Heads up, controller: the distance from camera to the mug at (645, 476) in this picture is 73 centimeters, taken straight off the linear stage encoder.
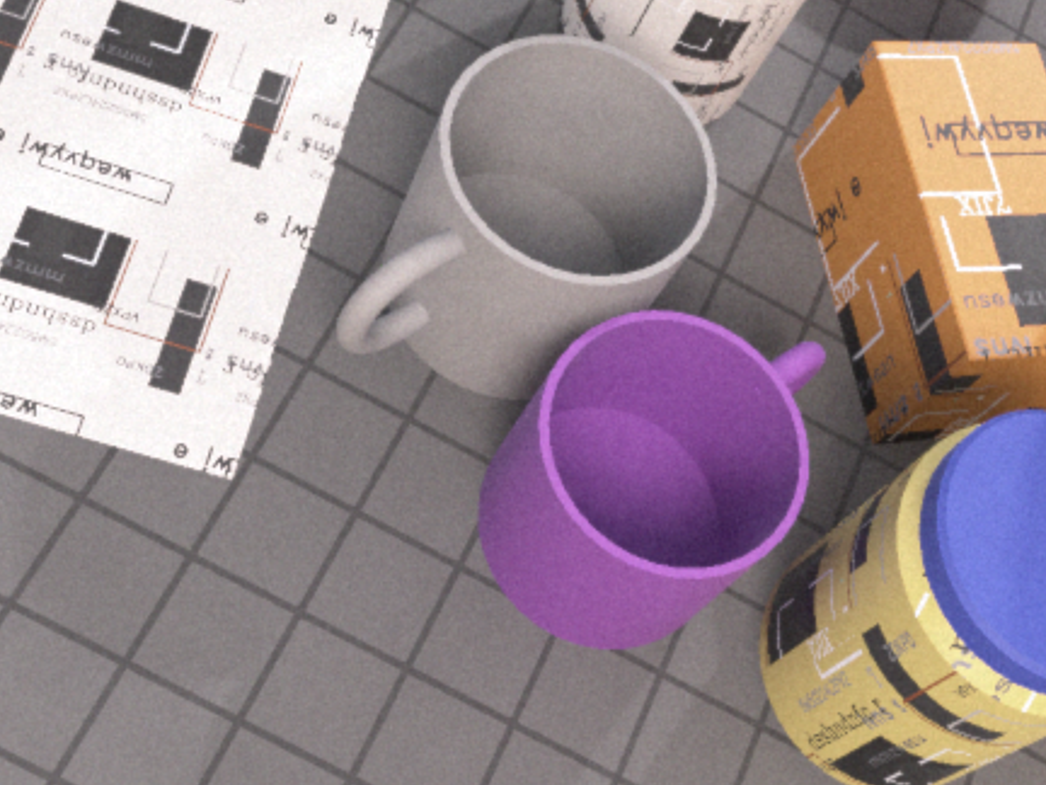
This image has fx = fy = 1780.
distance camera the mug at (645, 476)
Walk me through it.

Distance: about 73.0 cm, as given
So the depth is 73.0 cm.
